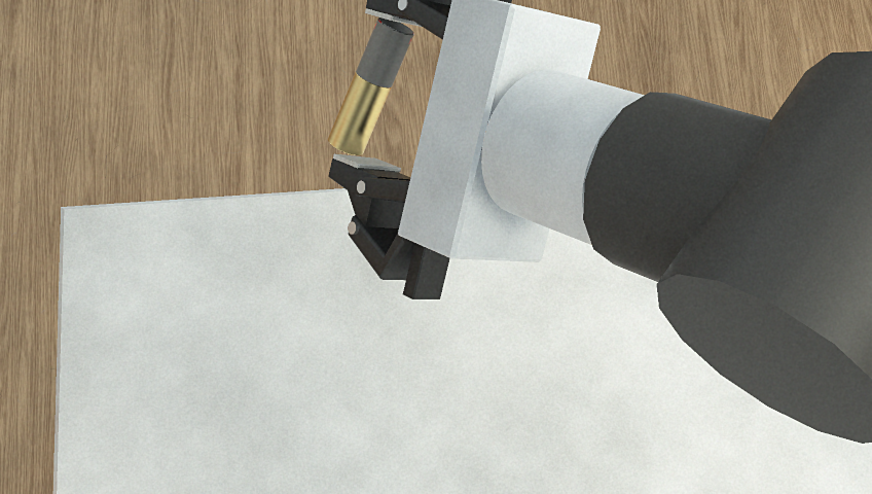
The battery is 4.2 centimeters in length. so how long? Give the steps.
Real span = 4.2 cm (as stated)
Answer: 4.2 cm
